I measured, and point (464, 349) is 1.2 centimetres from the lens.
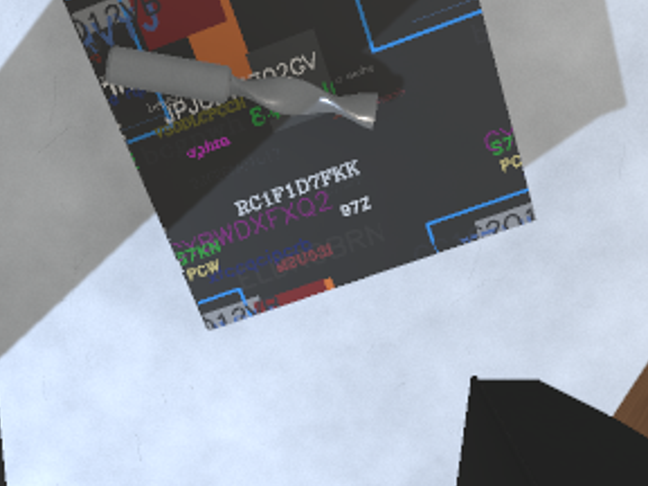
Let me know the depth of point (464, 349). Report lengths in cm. 1.2 centimetres can't be right. It looks like about 36.3 centimetres.
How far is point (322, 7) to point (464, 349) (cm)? 16 centimetres
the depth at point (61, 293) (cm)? 33.3 centimetres
